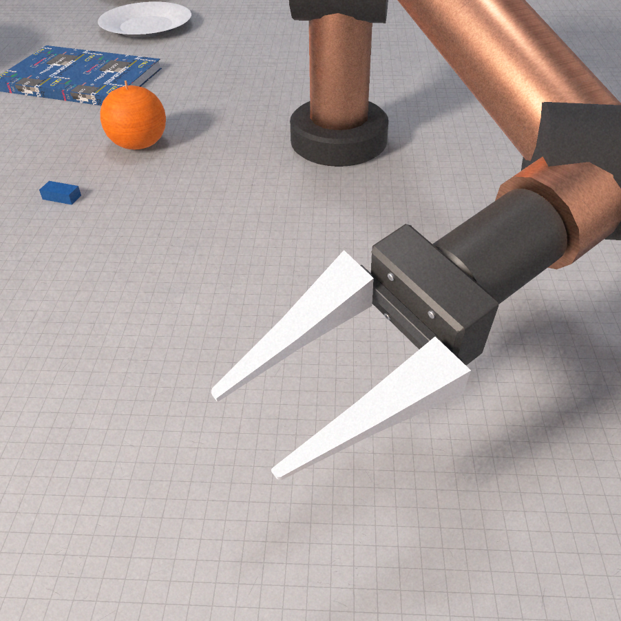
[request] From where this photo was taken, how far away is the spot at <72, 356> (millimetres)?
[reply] 541
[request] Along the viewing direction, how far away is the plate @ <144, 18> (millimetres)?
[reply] 1114
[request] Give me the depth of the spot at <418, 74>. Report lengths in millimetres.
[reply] 941
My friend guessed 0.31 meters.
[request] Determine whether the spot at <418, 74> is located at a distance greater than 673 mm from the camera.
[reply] Yes
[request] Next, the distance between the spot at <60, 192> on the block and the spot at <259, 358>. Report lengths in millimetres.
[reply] 436
